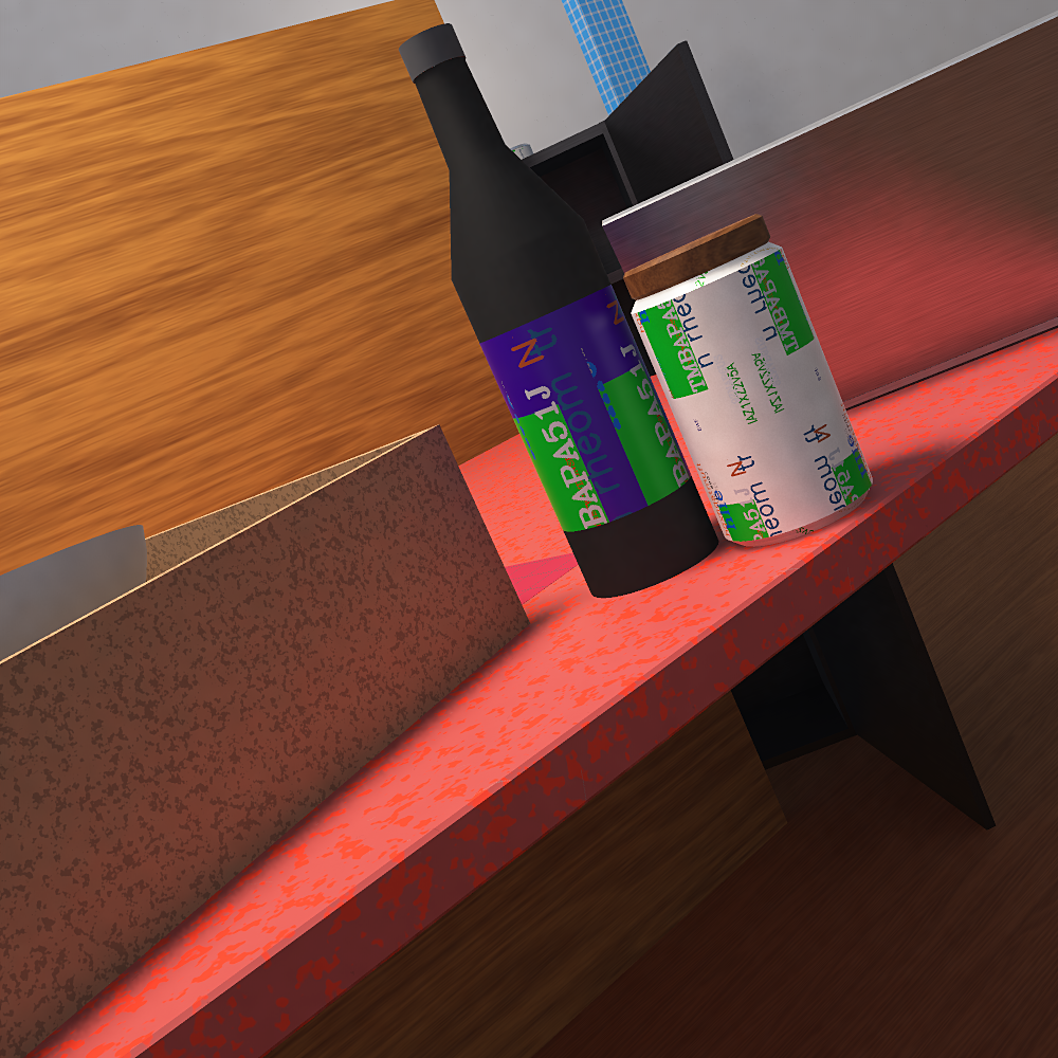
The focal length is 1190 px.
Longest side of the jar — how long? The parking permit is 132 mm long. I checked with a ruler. 152 mm
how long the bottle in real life 301 mm
